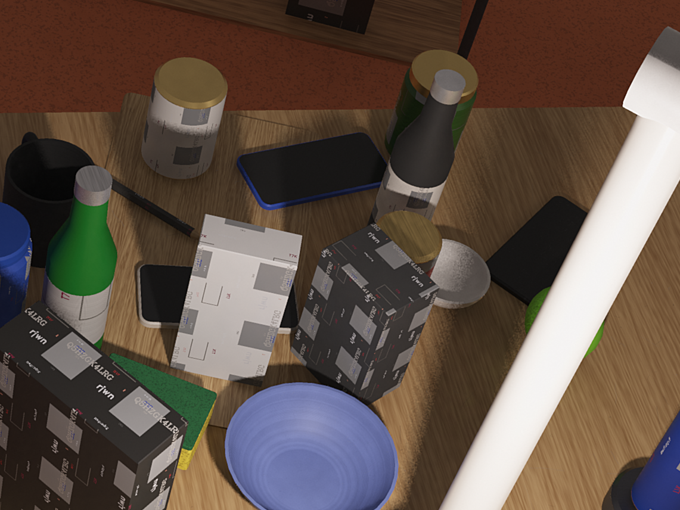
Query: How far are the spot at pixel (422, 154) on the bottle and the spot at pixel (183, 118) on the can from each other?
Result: They're about 0.24m apart.
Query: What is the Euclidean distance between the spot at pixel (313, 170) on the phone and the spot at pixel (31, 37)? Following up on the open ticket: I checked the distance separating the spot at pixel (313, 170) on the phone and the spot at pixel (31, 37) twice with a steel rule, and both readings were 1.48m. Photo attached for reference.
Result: From what you told me, 1.48m.
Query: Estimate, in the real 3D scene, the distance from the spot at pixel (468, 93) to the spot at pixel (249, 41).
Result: 1.54m
